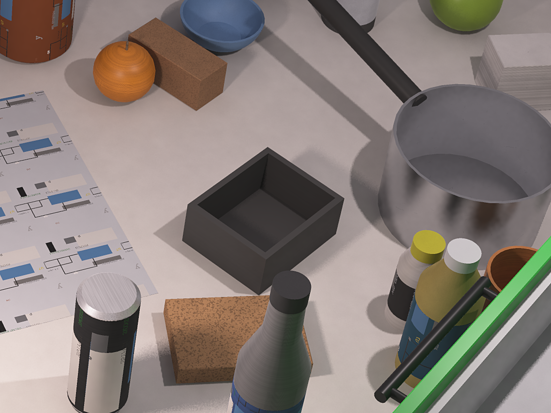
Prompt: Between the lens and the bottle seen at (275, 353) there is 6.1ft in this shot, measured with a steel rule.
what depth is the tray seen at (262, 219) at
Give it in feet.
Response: 7.6

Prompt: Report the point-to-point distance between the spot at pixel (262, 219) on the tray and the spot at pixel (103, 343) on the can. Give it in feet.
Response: 1.4

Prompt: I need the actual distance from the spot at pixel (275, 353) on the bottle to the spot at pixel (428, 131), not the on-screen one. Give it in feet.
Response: 2.2

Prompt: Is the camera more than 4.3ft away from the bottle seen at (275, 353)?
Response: Yes

